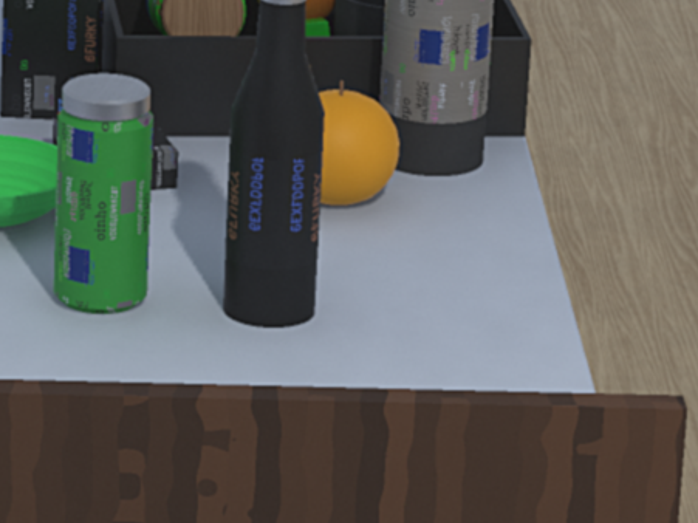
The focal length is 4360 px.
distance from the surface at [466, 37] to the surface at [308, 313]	0.32 metres
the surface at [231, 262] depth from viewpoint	2.81 metres
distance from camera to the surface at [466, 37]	3.05 metres
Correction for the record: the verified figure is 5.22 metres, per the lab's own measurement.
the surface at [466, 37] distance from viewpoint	5.22 metres
